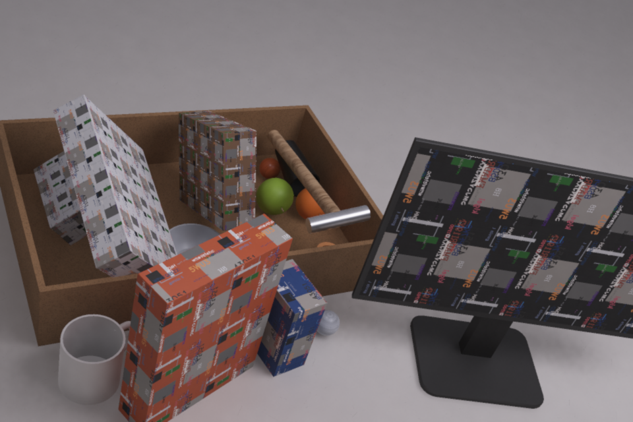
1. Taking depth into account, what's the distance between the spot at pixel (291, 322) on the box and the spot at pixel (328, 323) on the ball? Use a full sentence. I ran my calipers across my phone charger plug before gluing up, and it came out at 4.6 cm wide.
The spot at pixel (291, 322) on the box and the spot at pixel (328, 323) on the ball are 15.8 cm apart.
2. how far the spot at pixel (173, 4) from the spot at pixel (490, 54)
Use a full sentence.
The direct distance between the spot at pixel (173, 4) and the spot at pixel (490, 54) works out to 90.7 cm.
